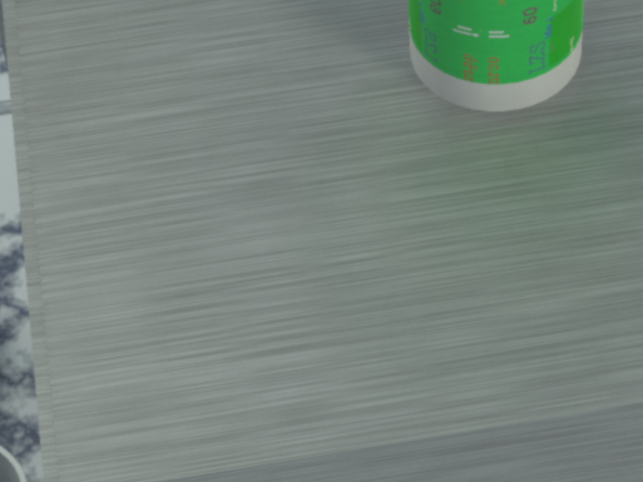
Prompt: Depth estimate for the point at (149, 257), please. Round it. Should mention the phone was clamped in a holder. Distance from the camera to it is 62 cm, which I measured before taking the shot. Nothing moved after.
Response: 62 cm

